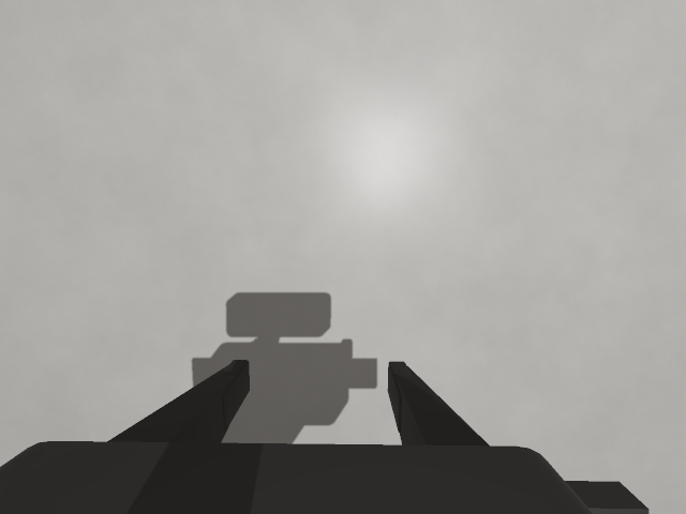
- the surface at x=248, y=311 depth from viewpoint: 18.9 cm
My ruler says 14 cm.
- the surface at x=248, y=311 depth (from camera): 14 cm
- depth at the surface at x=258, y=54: 12.8 cm
